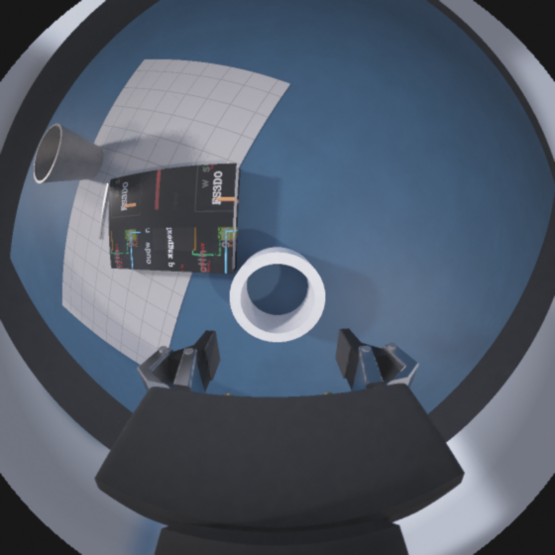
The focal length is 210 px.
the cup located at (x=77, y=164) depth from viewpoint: 16 centimetres.
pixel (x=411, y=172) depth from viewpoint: 22 centimetres.
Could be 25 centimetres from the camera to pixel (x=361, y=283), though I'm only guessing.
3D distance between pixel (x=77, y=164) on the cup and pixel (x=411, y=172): 45 centimetres.
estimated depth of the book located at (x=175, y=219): 21 centimetres.
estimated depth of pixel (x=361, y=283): 26 centimetres.
